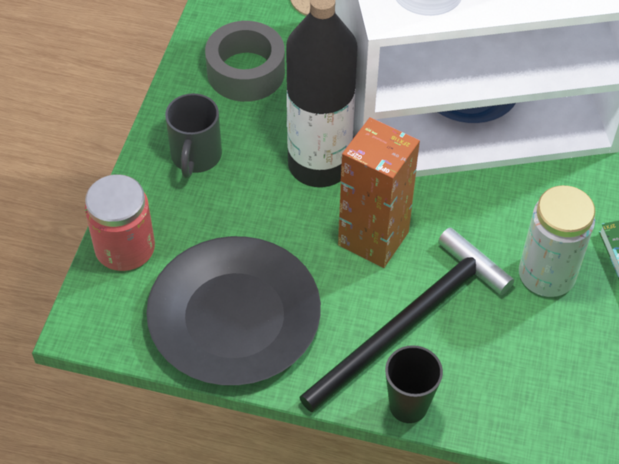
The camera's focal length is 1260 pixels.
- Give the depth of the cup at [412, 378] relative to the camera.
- 1.52 m.
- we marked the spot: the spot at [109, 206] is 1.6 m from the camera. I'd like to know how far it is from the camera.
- 1.6 m.
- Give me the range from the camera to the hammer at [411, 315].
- 1.62 m.
